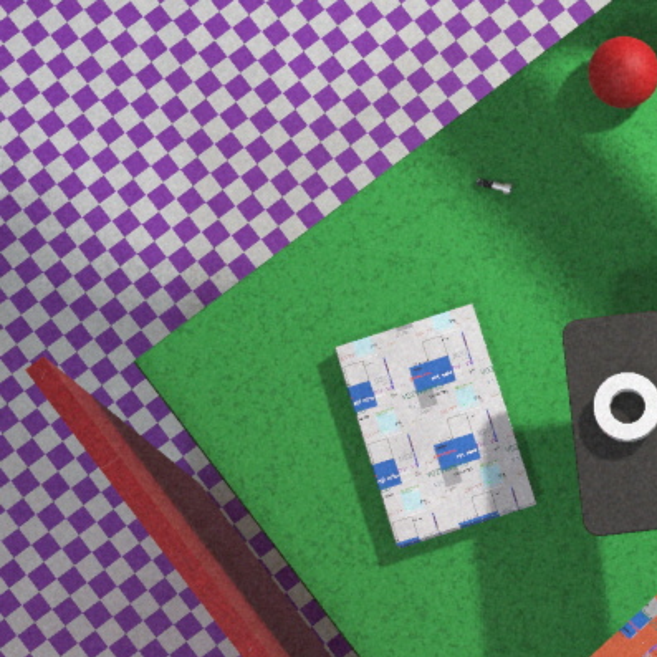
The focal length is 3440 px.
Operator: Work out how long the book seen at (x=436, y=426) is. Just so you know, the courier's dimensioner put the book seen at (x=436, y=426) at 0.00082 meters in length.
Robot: Roughly 0.19 meters. The 0.00082 meters figure must have the wrong number or unit.
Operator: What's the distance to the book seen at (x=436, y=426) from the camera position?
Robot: 3.15 meters.
